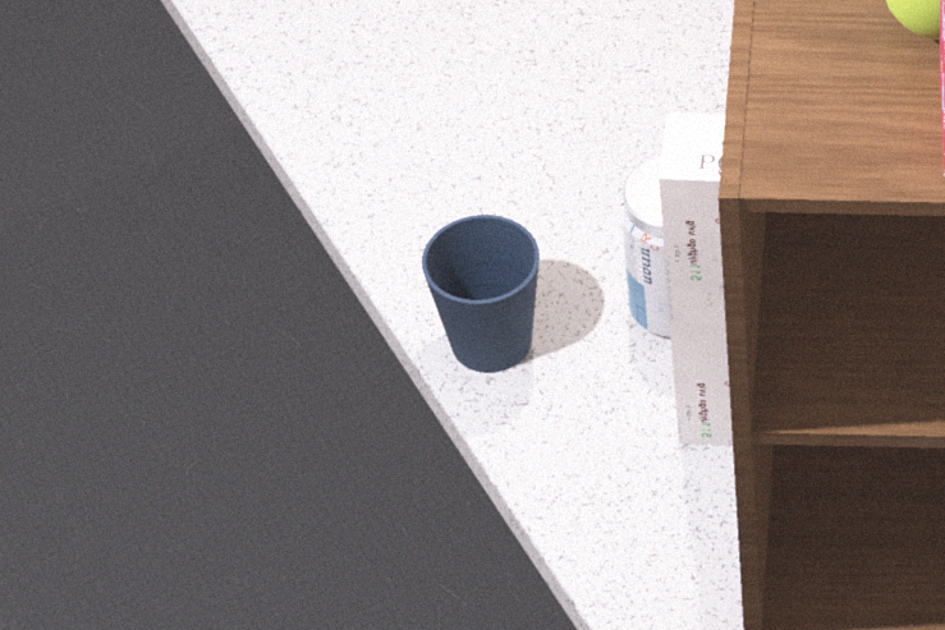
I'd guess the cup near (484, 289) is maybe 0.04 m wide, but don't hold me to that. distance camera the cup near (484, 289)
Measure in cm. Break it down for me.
Physical span ≈ 7.0 cm
Opposite edges: (431, 293), (535, 293)
Span in the image = 535 - 431 = 104 px
Focal length ≈ 3780 px
Distance from the camera = focal length × physical span / span in the image = 3780 × 7.0 / 104 = 254.4 cm
